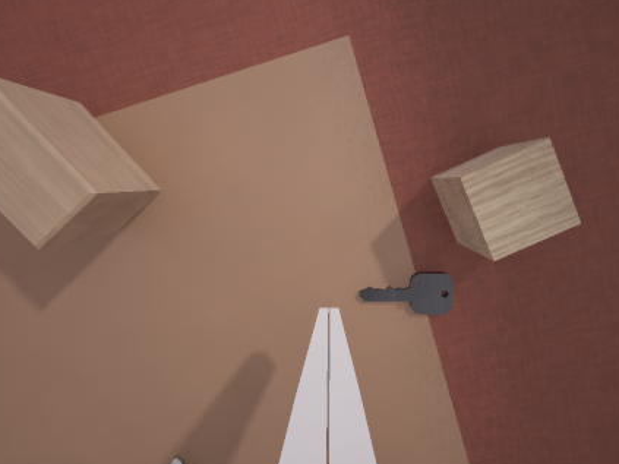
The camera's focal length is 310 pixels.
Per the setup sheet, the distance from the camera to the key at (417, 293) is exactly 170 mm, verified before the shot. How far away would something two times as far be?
340 mm

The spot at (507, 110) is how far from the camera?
153 mm

